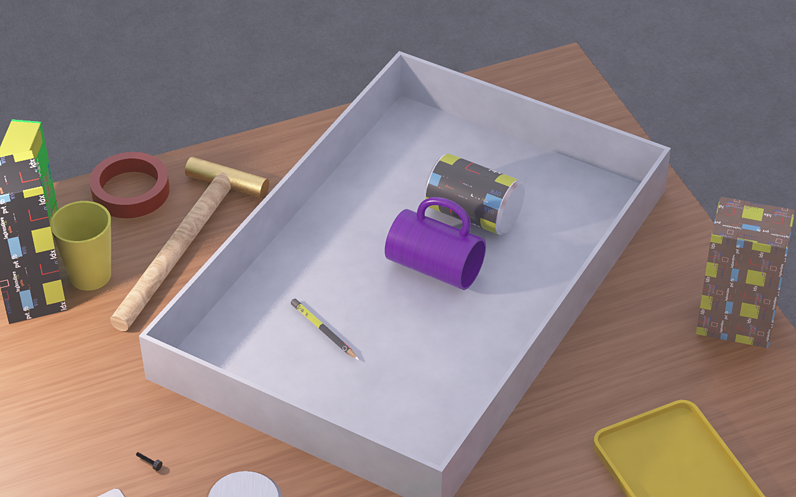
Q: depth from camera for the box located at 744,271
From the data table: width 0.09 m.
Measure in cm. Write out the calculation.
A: Actual span ≈ 9.0 cm, as given
Endpoints: (706, 264), (781, 279)
Span in pixels = √((781 − 706)² + (279 − 264)²) = 76 px
Focal length ≈ 1830 px
Depth = focal length × actual span / span in pixels = 1830 × 9.0 / 76 = 216.7 cm
